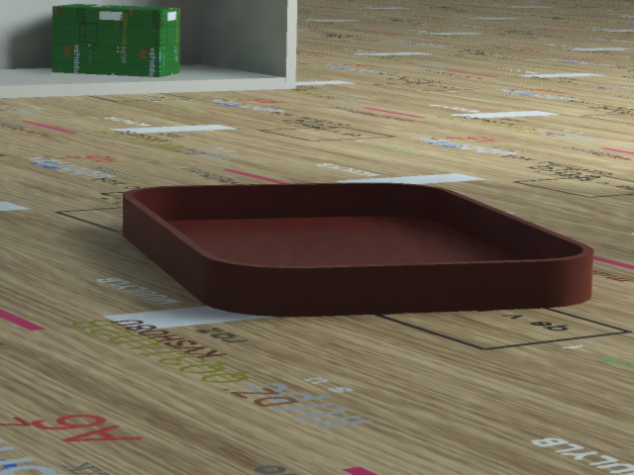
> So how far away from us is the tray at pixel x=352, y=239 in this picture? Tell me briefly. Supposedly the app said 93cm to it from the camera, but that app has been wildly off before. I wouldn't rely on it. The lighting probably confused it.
Estimated at 121.6cm.
